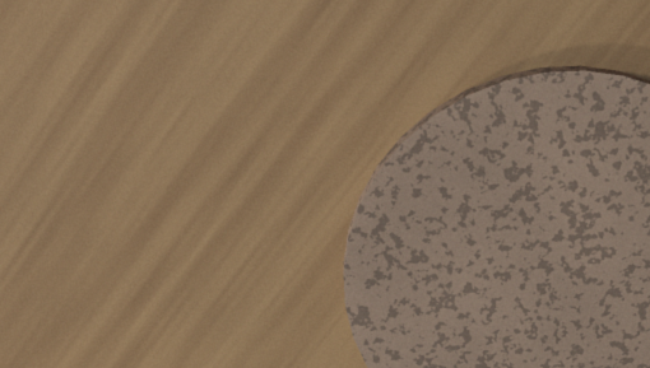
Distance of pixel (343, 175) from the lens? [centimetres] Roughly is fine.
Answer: Depth: 23 cm.
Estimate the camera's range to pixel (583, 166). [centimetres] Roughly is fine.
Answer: The depth is 23 cm.
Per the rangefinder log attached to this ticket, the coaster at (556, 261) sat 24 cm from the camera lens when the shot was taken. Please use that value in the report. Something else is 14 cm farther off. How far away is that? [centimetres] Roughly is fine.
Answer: It works out to 38 cm.
